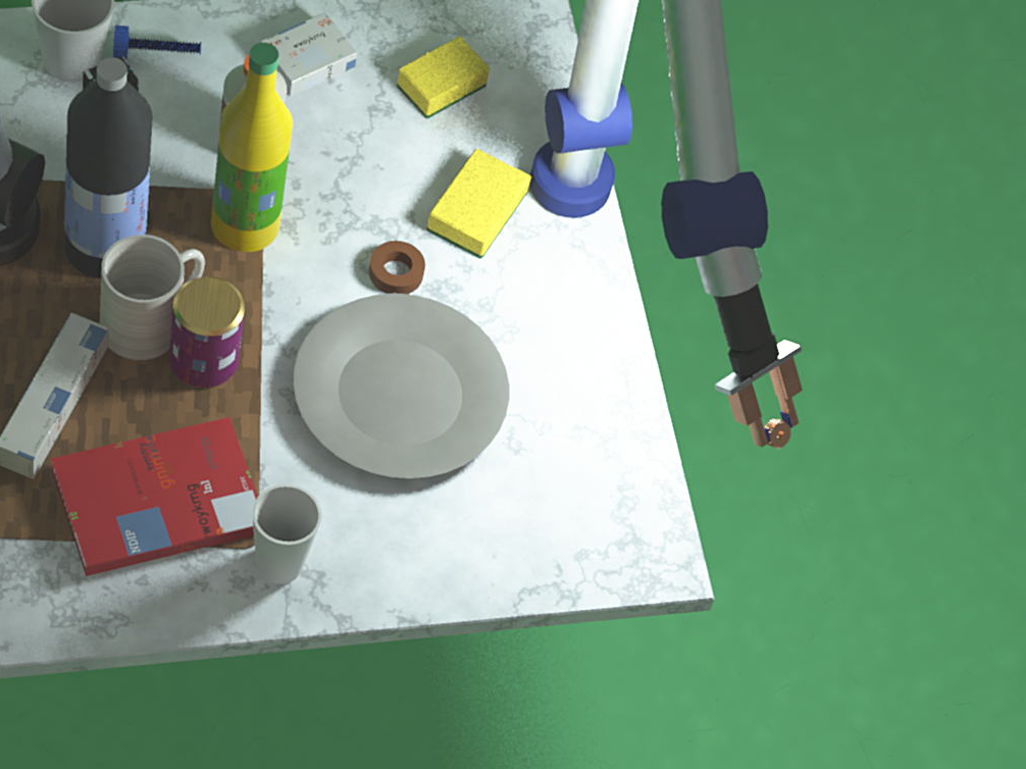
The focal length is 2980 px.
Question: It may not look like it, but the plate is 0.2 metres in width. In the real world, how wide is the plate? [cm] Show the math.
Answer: Physical size = 20.0 cm, as given
No estimate is needed, so the answer is 20.0 cm.
